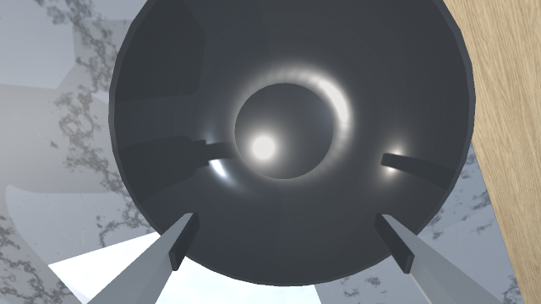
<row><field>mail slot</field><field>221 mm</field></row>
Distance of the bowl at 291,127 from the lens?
158 mm
